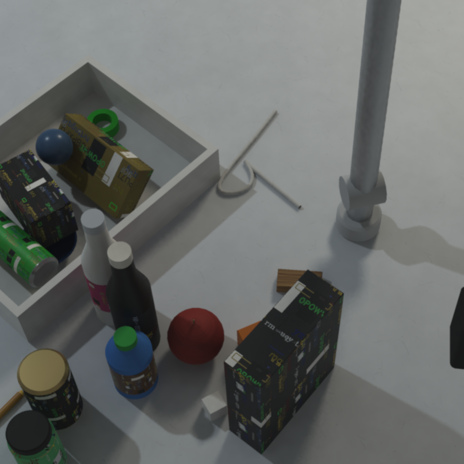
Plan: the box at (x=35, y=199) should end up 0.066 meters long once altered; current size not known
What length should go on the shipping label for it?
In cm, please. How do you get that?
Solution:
Depth ≈ 143.4 cm
Endpoints: (7, 160), (63, 238)
Size in pixels = sqrt((63 - 7)^2 + (238 - 160)^2) = 96 px
Focal length ≈ 960 px
Real size = depth * size in pixels / focal length = 143.4 * 96 / 960 = 14.3 cm
